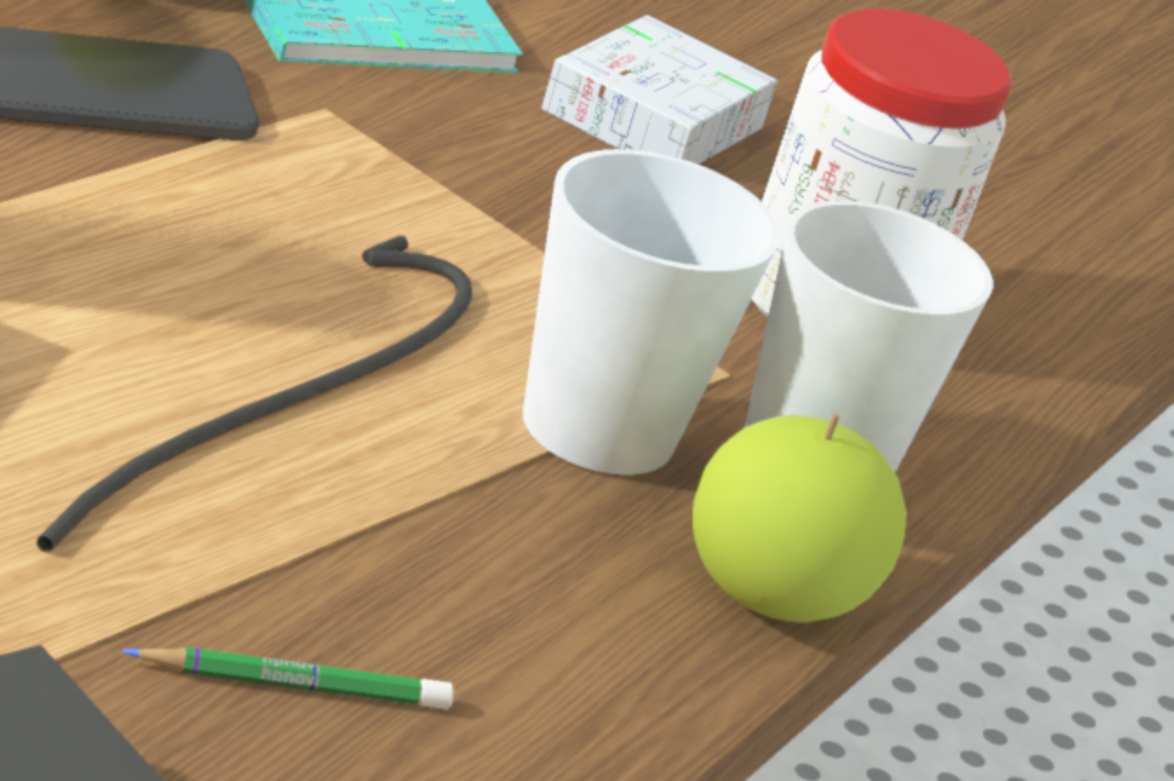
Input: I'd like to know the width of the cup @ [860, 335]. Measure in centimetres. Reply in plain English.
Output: I'd estimate 7cm.
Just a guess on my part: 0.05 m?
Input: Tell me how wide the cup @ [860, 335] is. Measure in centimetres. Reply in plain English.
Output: I'd say 7cm.
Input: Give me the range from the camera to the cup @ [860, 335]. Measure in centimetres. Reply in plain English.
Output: Looks like 122cm.
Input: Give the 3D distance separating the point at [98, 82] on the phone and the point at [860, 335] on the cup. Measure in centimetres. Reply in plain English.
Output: About 39cm, straight-line.
